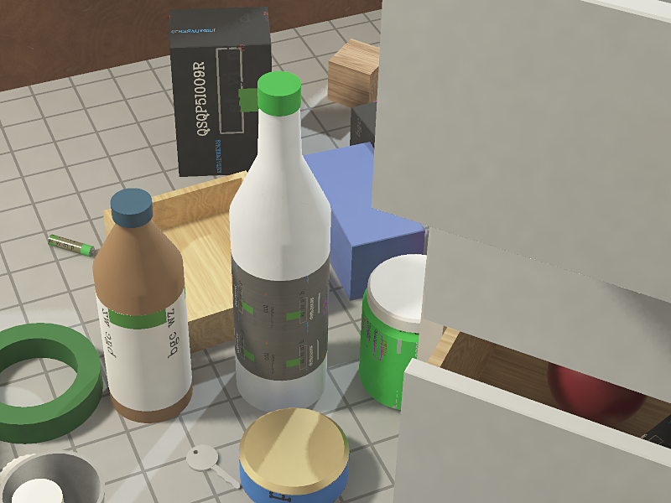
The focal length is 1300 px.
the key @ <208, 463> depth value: 102.6cm
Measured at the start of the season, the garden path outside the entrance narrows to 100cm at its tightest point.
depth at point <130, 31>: 141.3cm
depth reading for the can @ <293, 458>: 99.1cm
